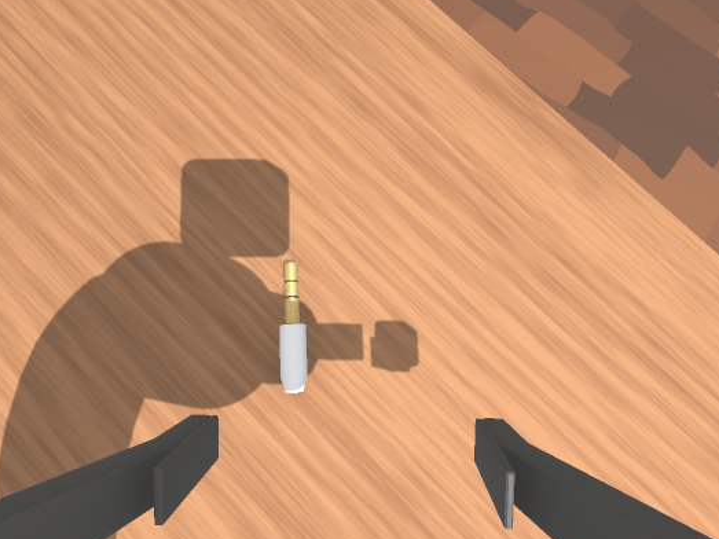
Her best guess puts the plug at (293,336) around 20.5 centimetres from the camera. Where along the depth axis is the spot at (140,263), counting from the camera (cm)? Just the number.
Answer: 22.3
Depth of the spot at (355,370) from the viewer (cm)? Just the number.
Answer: 20.7
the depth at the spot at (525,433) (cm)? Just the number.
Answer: 19.7
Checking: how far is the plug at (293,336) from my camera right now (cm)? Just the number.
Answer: 20
